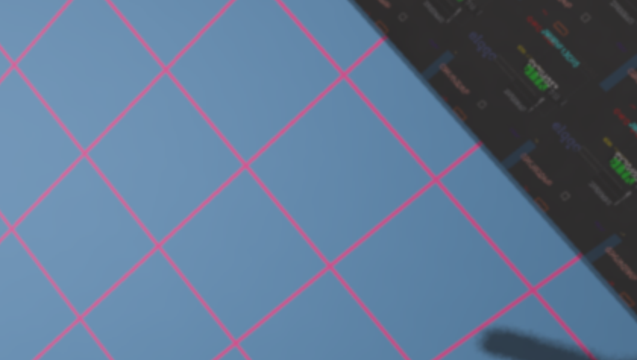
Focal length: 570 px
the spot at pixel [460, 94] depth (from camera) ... 105.9 centimeters
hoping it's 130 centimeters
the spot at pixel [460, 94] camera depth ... 105.9 centimeters
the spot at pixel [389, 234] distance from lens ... 24.5 centimeters
